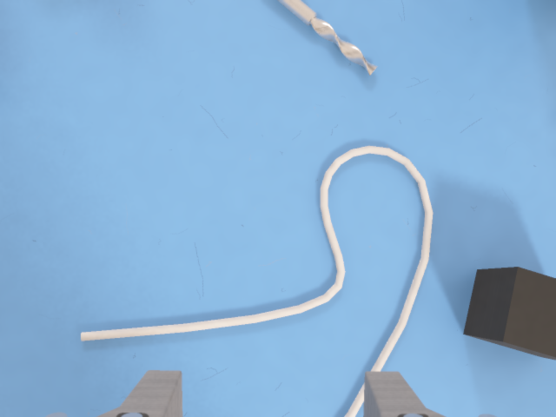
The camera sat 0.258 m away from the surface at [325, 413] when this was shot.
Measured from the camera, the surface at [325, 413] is 0.258 m away.
